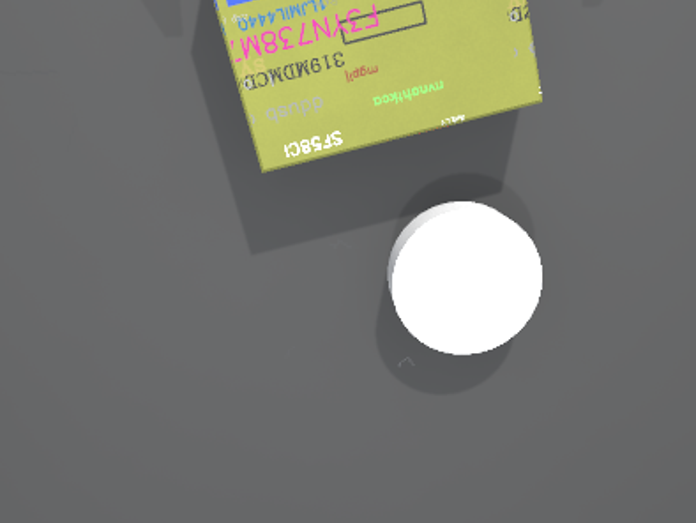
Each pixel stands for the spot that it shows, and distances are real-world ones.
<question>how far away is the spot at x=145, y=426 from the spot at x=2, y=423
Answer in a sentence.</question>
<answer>A string stretched from the spot at x=2, y=423 to the spot at x=145, y=426 would measure 0.047 m.</answer>
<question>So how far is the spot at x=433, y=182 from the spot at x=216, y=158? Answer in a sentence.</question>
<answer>In the real scene, the spot at x=433, y=182 and the spot at x=216, y=158 are separated by 0.067 m, point to point.</answer>
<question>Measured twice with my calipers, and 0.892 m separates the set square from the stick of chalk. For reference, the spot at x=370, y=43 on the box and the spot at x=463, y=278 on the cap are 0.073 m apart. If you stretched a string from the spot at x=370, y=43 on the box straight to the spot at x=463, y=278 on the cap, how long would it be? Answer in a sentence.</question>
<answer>In the real scene, the spot at x=370, y=43 on the box and the spot at x=463, y=278 on the cap are separated by 0.073 m, point to point.</answer>
